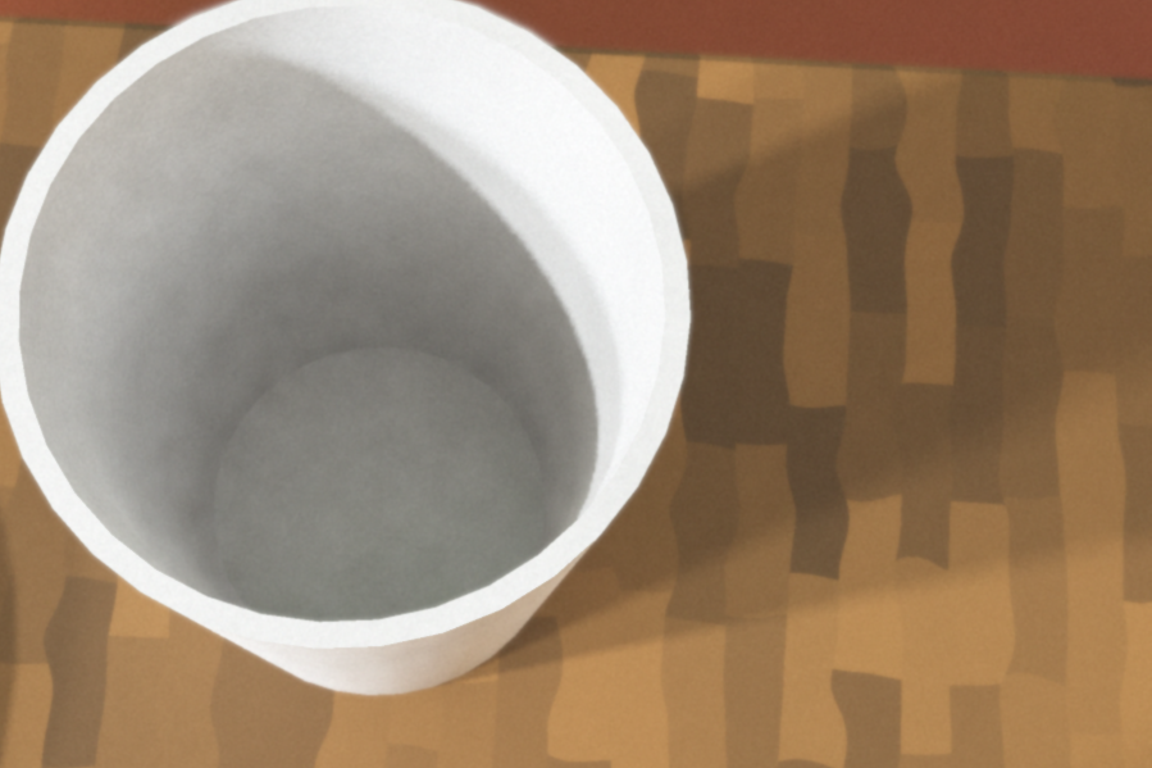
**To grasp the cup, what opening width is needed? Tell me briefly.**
8.2 cm, roughly.

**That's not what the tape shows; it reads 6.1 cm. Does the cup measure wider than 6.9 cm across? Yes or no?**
no

